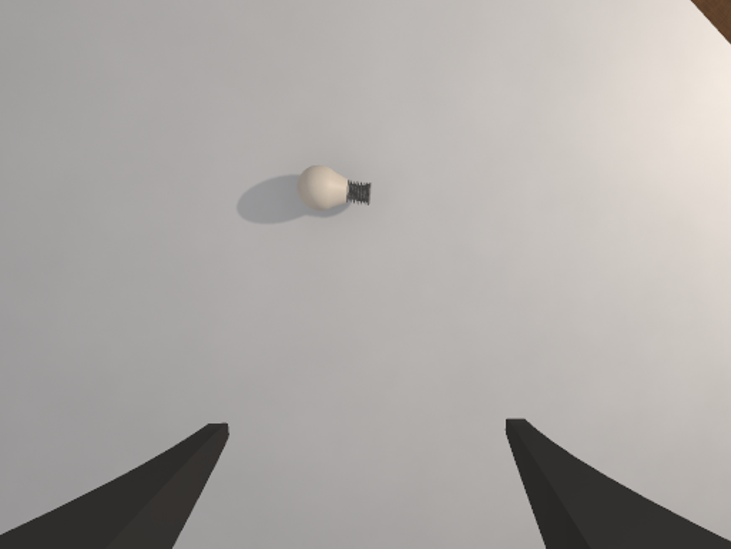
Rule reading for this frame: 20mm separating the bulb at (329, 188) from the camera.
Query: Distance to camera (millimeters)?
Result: It looks closer to 246mm, so I'd double-check that 20mm.
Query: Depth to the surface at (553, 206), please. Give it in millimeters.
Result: 278mm
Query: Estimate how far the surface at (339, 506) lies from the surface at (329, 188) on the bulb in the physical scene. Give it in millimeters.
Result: 222mm
